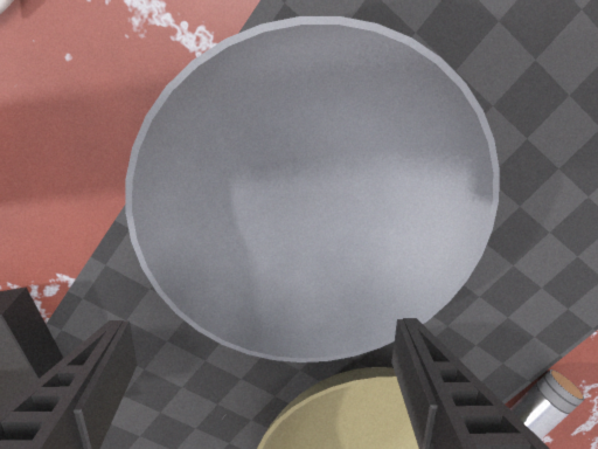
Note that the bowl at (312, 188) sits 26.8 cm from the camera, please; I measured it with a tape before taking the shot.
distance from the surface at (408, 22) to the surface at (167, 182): 15.6 cm
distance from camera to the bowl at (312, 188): 26.8 cm
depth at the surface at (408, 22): 23.5 cm
